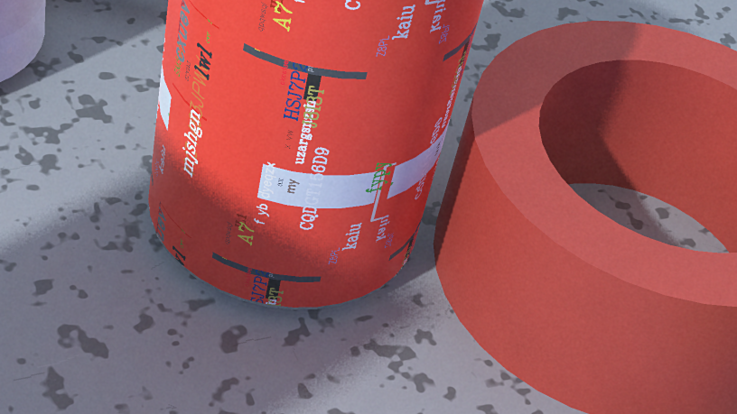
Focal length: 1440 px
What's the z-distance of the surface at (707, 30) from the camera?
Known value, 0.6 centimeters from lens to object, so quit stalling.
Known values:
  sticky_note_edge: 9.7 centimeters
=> That 0.6 centimeters doesn't fit this picture. I'd estimate 51.1 centimeters.
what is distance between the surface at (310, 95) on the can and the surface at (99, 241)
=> Roughly 9 centimeters
